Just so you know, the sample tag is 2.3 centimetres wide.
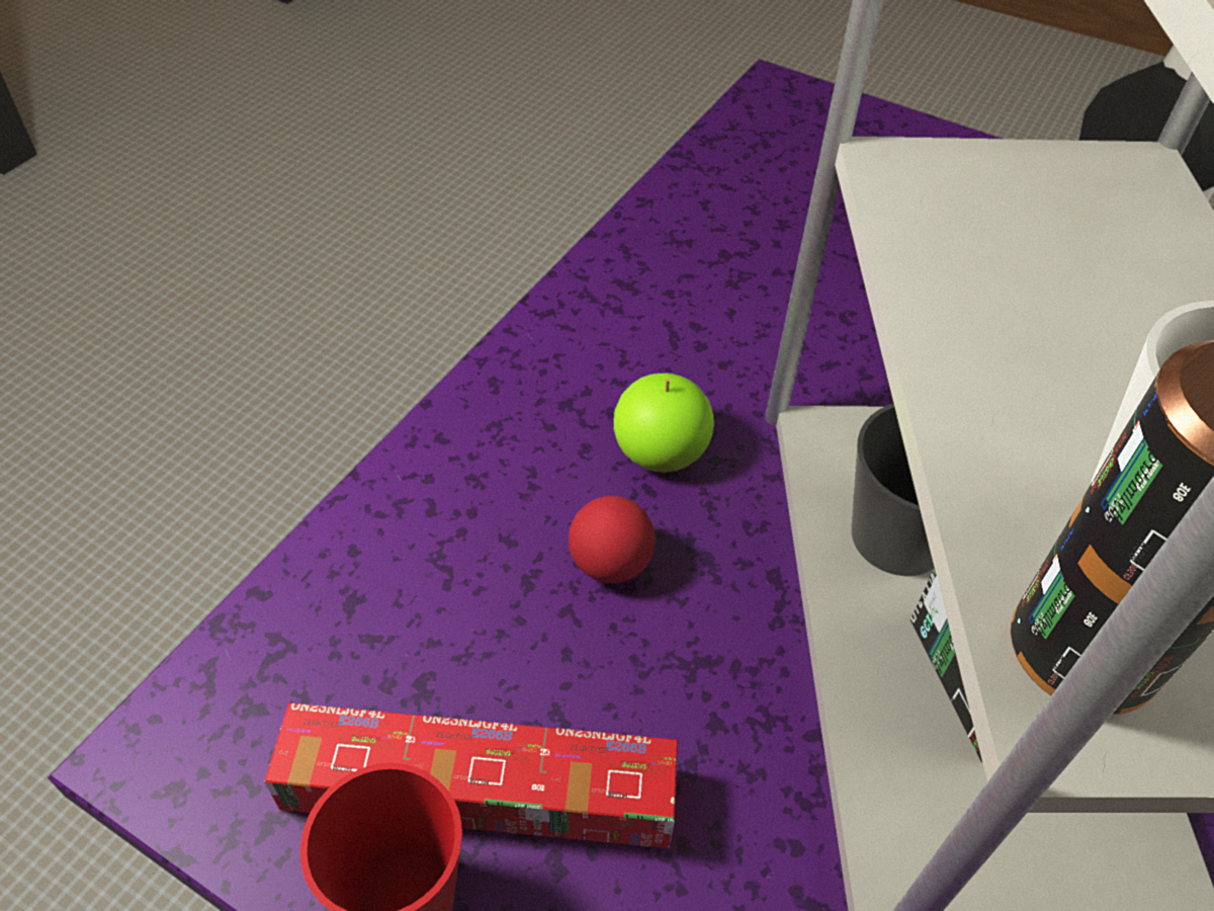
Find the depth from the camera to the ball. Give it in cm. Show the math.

True span ≈ 5.2 cm
Edge pixels: (569, 539), (655, 539)
Span in pixels = 655 - 569 = 86 px
Focal length ≈ 1070 px
Depth = focal length · true span / span in pixels = 1070 · 5.2 / 86 = 64.7 cm
